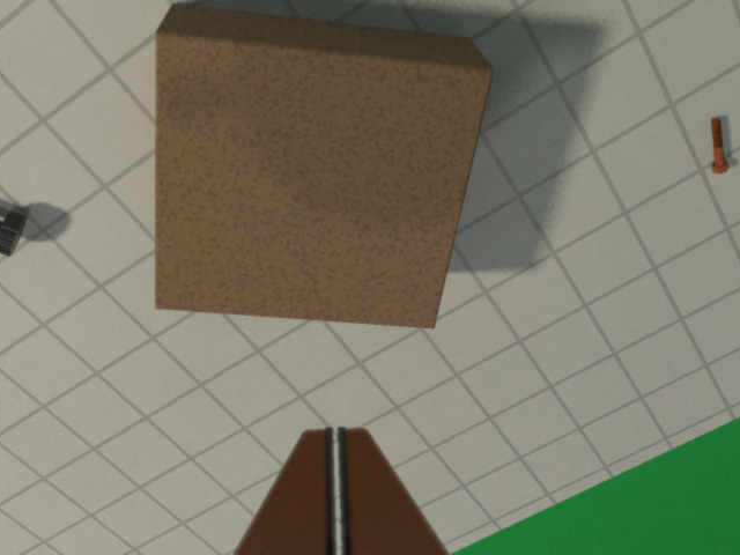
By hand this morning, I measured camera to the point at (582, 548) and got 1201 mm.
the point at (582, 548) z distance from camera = 1201 mm.
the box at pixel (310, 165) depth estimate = 194 mm.
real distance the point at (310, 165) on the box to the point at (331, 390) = 106 mm.
